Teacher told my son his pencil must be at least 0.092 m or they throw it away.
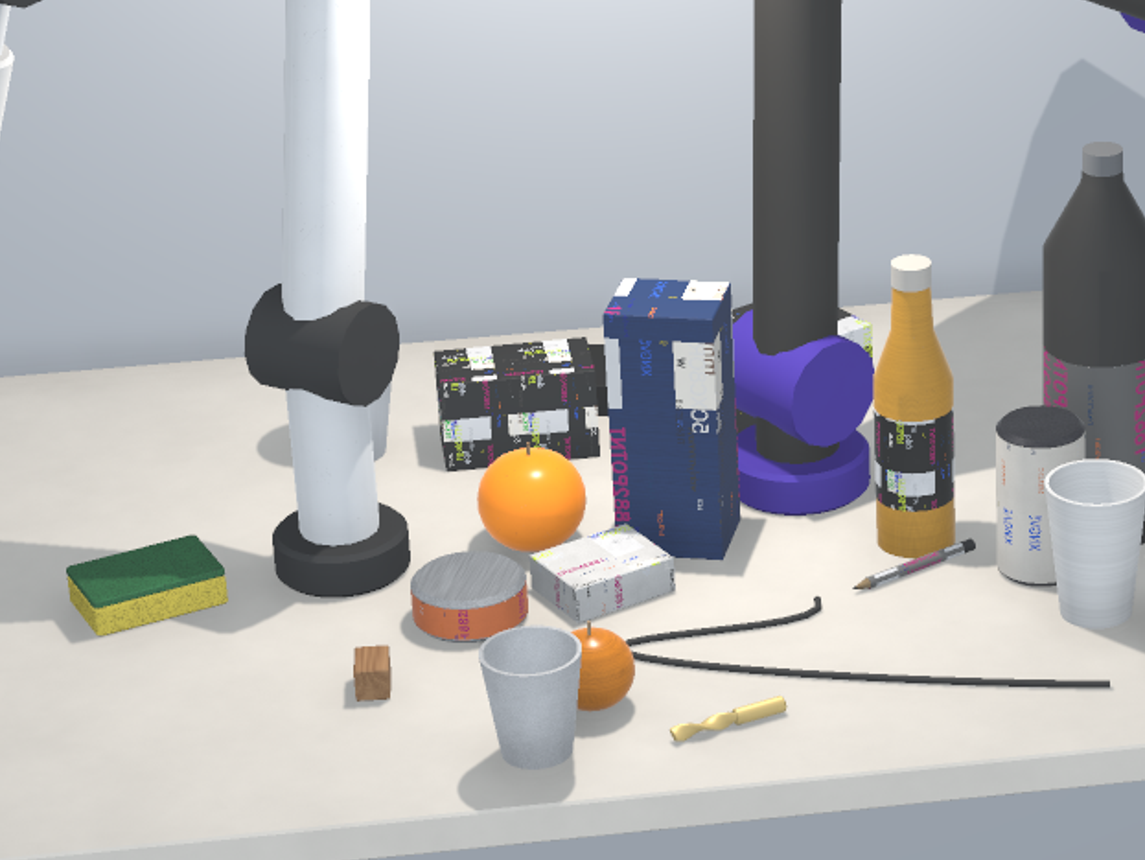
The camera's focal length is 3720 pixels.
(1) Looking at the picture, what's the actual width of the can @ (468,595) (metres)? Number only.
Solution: 0.08
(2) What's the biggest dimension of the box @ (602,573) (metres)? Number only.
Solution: 0.1
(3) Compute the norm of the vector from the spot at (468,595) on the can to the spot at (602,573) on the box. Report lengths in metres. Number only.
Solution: 0.1
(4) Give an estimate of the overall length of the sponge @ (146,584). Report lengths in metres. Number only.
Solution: 0.11
